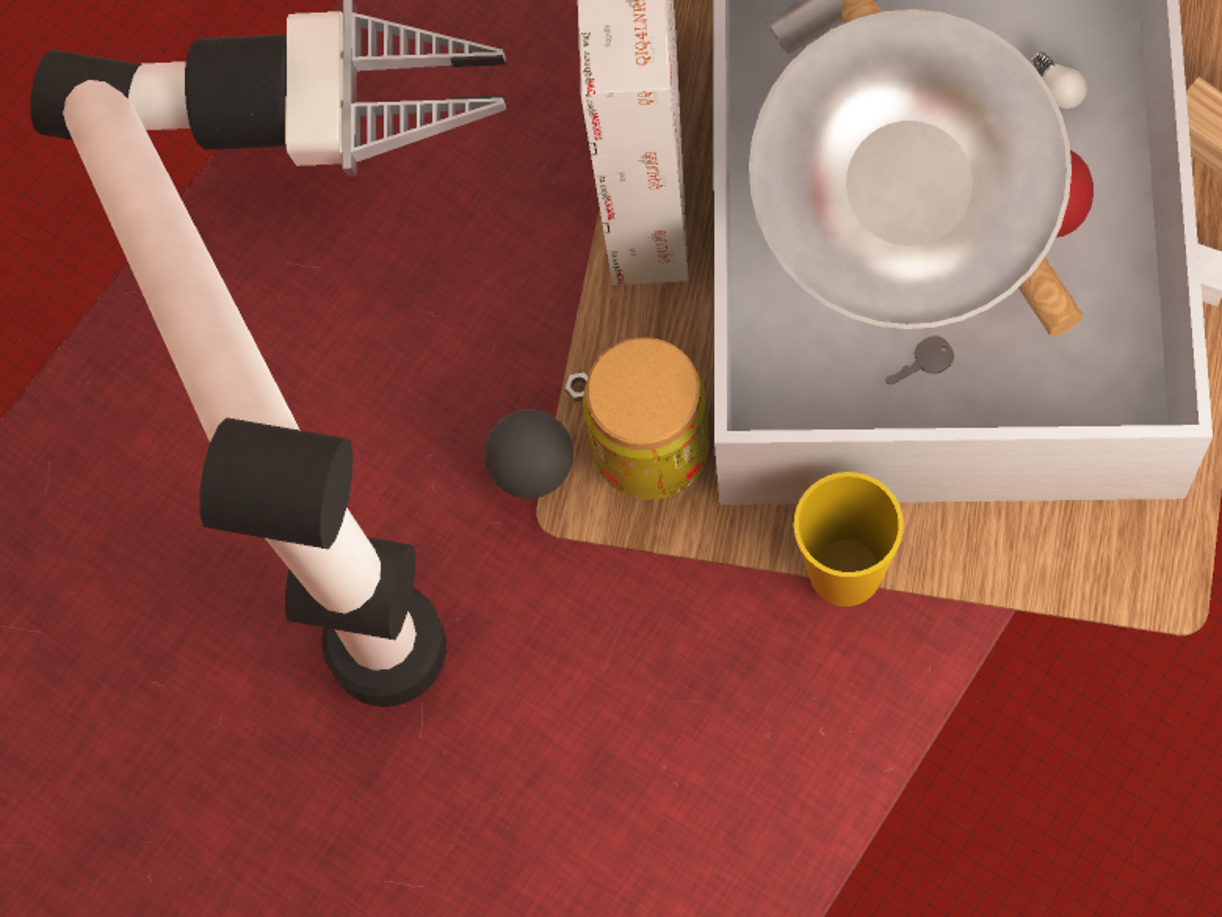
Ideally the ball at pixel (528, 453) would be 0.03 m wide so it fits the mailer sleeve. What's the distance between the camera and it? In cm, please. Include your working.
Real size ≈ 5.5 cm
Opposite edges: (484, 453), (572, 453)
Size in pixels = 572 − 484 = 88 px
Focal length ≈ 2620 px
Depth = focal length × real size ÷ size in pixels = 2620 × 5.5 ÷ 88 = 163.8 cm
